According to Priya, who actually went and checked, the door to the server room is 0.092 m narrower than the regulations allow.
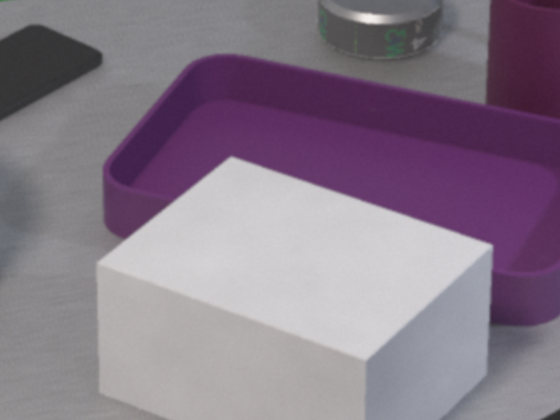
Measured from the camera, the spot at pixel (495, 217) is 2.21 m away.
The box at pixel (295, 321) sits 1.95 m from the camera.
